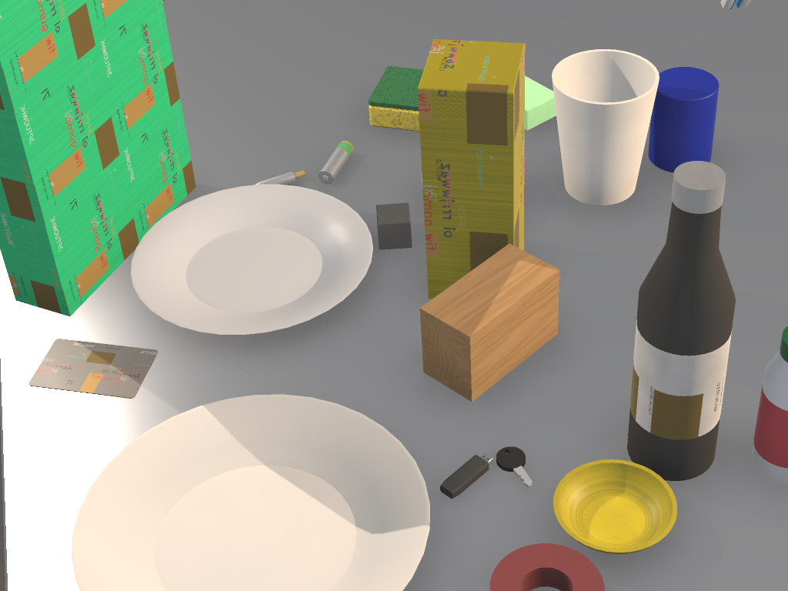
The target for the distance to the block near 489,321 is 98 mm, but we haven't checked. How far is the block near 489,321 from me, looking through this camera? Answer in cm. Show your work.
Physical size ≈ 12.4 cm
Edges: (424, 372), (555, 268)
Size in the image = √((555 - 424)² + (372 - 268)²) = 167 px
Focal length ≈ 1370 px
Distance = focal length × physical size / size in the image = 1370 × 12.4 / 167 = 101.7 cm
